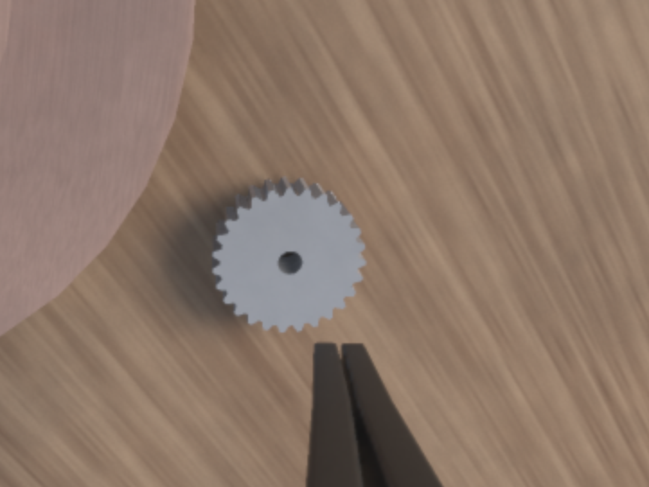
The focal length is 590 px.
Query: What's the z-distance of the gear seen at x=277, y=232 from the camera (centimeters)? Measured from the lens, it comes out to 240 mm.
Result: 24
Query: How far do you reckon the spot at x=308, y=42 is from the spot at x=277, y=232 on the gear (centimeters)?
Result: 7.8
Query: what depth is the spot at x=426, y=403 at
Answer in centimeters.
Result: 30.6
